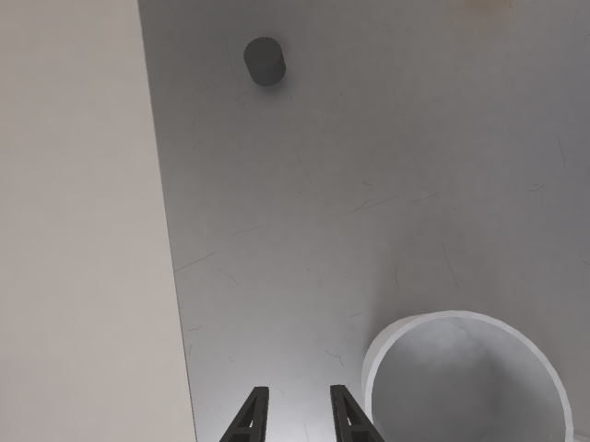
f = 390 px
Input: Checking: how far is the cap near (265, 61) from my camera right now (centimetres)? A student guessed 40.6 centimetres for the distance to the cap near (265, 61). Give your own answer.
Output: 31.9
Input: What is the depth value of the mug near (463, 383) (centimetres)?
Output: 25.5
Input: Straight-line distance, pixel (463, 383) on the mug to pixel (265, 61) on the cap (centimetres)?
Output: 28
